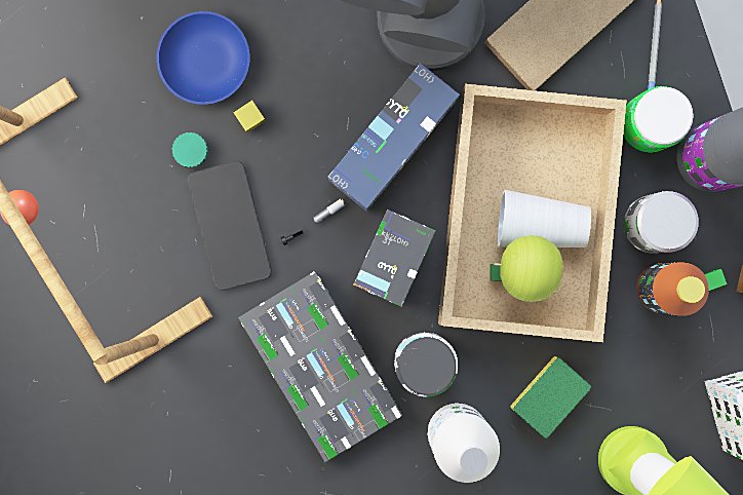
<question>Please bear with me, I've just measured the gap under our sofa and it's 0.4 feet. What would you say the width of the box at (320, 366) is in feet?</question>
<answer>0.4</answer>
